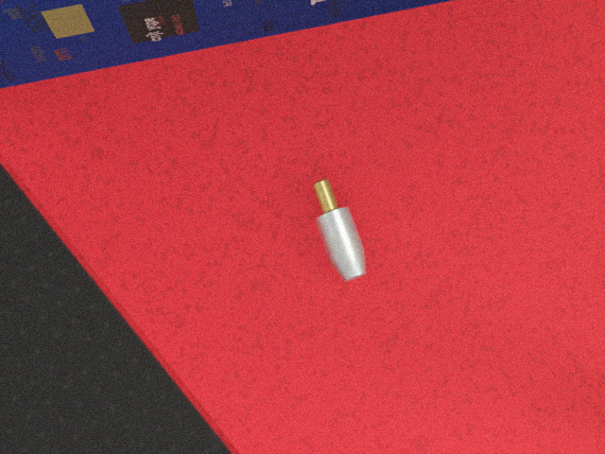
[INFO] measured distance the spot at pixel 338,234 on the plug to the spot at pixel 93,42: 9 centimetres
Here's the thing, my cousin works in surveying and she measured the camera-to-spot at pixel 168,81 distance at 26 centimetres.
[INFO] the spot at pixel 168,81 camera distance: 26 centimetres
